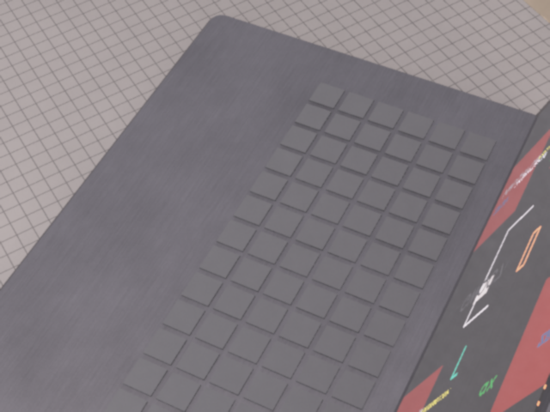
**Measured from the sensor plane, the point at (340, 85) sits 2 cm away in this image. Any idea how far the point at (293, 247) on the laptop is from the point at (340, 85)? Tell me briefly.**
Estimated: 12.3 cm.

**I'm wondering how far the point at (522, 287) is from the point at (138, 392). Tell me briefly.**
Around 20.4 cm, point to point.

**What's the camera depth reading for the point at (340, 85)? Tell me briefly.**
I think there's been a mix-up: it looks like 63.9 cm, not 2 cm.

